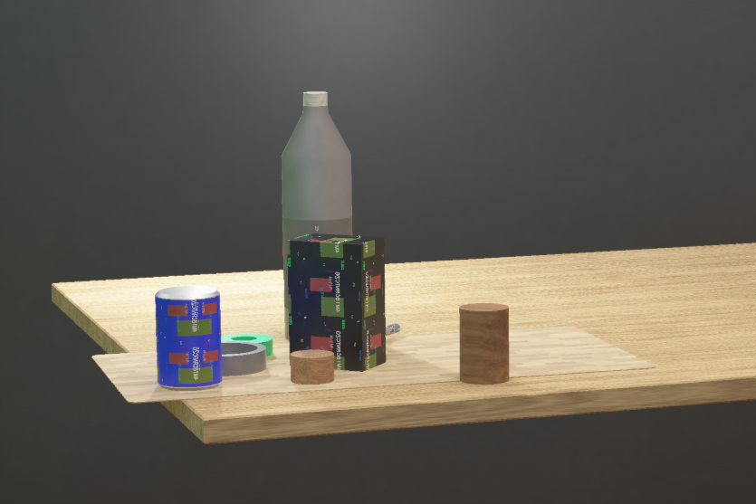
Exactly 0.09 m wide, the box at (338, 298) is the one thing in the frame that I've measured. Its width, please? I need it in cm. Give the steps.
Physical span ≈ 9.0 cm (your figure)
Answer: 9.0 cm
